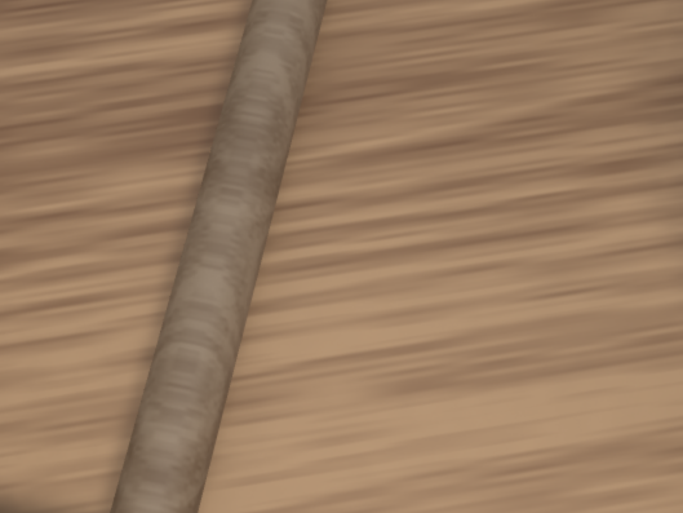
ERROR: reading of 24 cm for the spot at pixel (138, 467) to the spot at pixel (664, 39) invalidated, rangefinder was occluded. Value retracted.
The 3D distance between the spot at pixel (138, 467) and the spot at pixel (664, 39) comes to 23 cm.
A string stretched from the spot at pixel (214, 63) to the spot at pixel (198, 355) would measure 12 cm.
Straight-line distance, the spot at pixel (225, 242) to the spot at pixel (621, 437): 14 cm.
